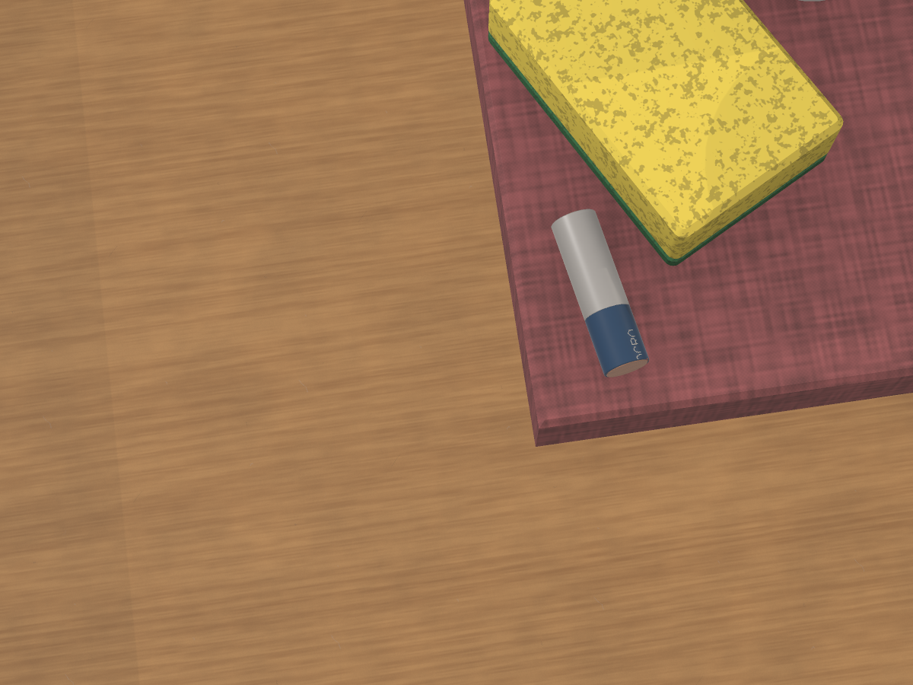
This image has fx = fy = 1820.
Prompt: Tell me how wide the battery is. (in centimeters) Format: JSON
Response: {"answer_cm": 1.4}

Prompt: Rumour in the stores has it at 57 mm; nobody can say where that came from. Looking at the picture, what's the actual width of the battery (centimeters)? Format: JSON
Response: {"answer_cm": 1.4}

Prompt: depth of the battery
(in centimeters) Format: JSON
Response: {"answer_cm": 54.3}

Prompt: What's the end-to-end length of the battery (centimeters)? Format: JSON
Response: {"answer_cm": 5.1}

